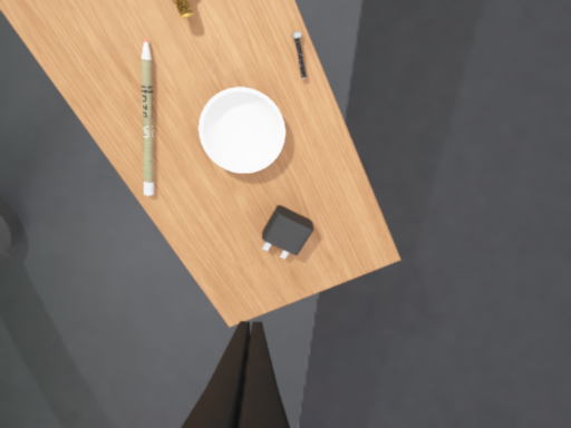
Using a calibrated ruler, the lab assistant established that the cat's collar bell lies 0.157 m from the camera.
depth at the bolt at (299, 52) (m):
0.321
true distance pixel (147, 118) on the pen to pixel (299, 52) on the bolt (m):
0.153
